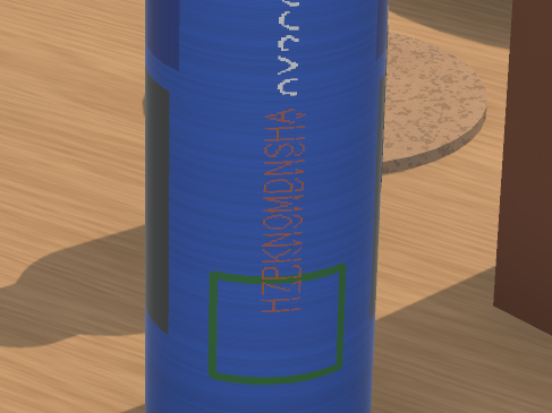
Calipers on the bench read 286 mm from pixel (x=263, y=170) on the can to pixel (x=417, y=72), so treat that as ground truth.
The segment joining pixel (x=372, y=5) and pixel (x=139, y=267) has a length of 188 mm.
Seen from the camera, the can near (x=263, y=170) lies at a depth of 687 mm.
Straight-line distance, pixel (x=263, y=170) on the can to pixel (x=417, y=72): 286 mm.
